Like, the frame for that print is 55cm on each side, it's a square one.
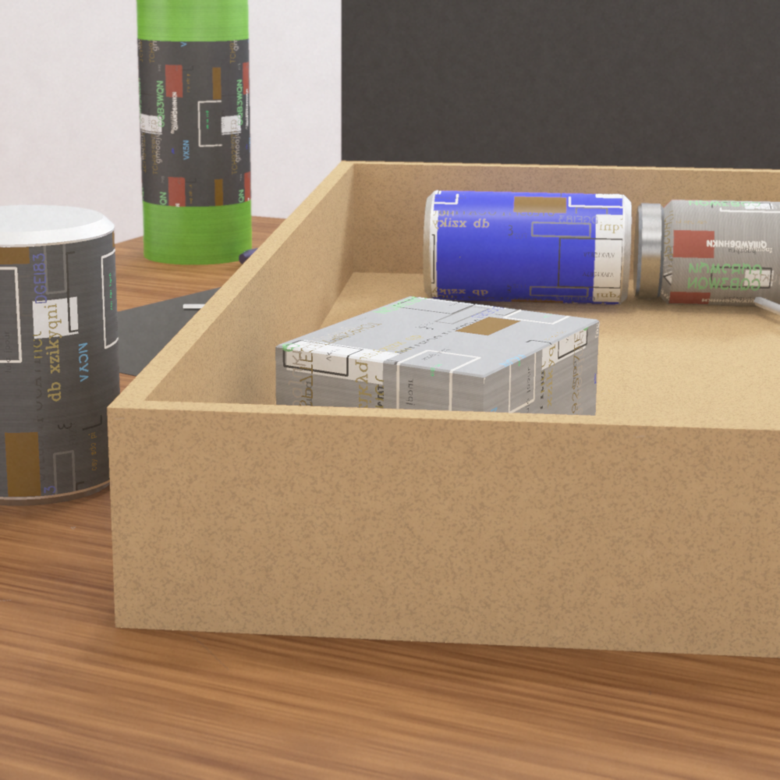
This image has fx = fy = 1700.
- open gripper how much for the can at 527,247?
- About 6.5cm across.
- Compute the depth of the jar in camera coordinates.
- Depth: 99.7cm.
